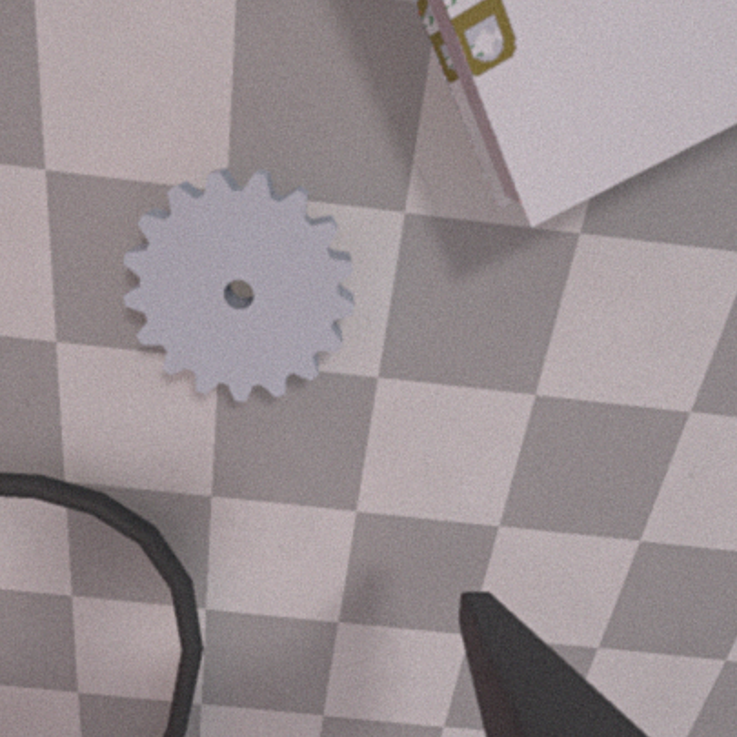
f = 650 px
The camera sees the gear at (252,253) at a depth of 0.122 m.
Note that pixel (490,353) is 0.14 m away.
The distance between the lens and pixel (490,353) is 0.14 m.
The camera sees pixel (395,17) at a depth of 0.117 m.
